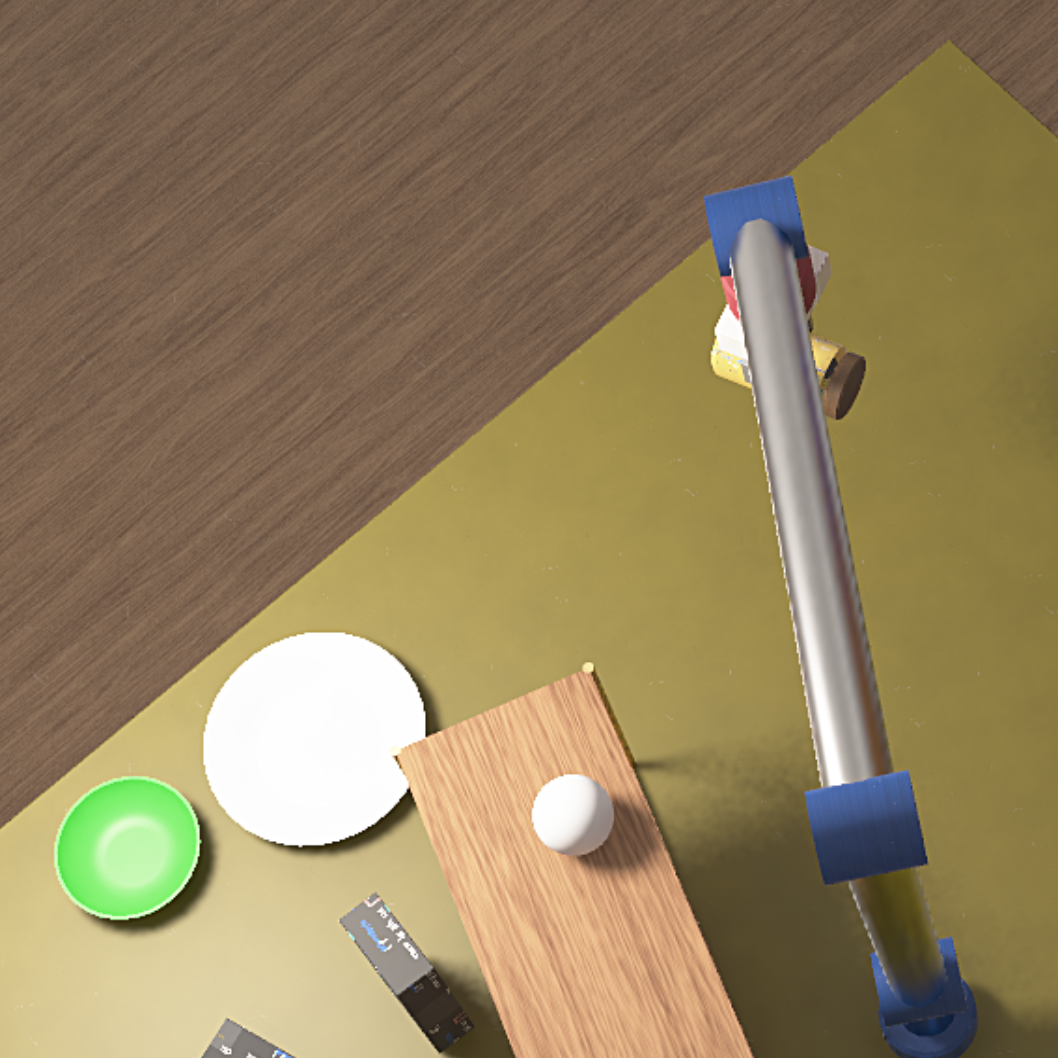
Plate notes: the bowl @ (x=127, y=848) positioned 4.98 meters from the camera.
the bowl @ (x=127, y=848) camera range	4.98 meters.
